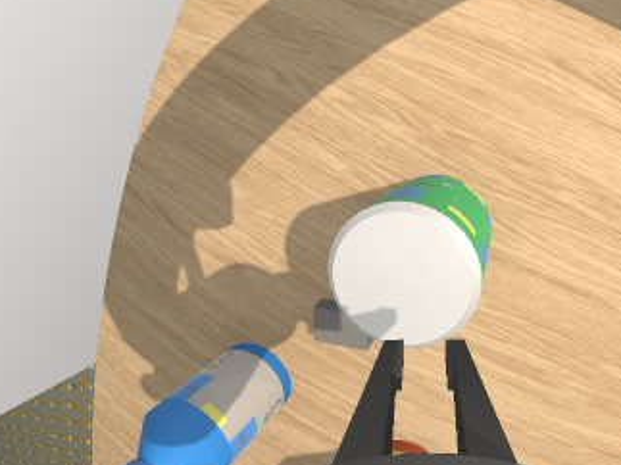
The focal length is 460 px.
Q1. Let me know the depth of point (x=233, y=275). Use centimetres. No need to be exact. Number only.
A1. 39

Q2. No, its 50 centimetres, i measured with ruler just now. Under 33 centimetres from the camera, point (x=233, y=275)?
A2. no

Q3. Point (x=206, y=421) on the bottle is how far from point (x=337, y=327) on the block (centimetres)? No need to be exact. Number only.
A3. 15

